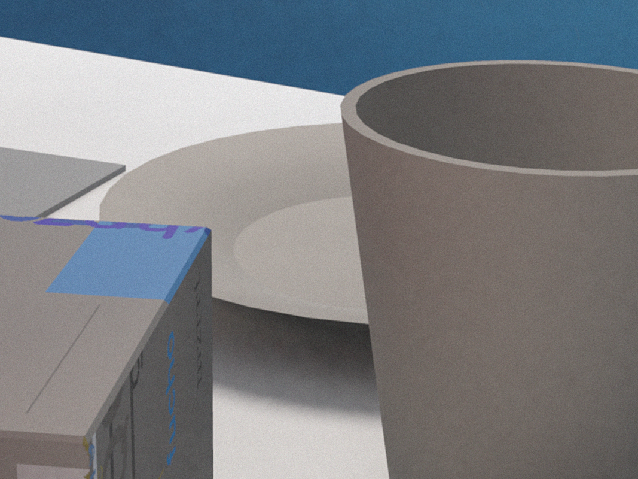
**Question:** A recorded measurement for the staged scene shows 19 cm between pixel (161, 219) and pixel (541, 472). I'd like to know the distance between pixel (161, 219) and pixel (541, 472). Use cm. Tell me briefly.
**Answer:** 19 cm

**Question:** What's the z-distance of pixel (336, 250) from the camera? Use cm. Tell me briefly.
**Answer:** 48.4 cm from the camera.

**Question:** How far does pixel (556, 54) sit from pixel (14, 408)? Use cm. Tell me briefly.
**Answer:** 61.6 cm

